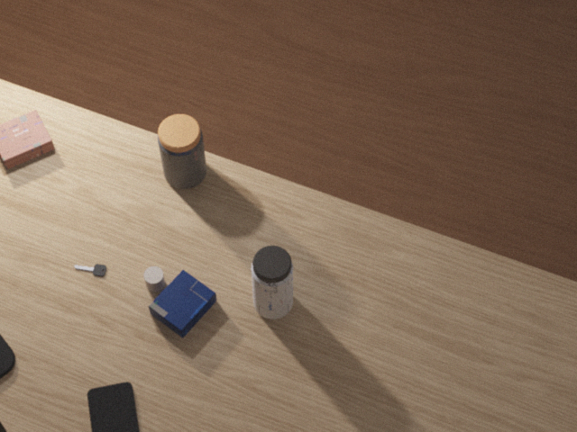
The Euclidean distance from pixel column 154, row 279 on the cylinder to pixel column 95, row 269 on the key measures 11 centimetres.
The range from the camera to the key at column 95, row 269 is 177 centimetres.
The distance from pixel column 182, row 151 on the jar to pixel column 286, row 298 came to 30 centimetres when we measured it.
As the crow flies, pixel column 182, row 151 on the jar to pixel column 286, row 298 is 30 centimetres.
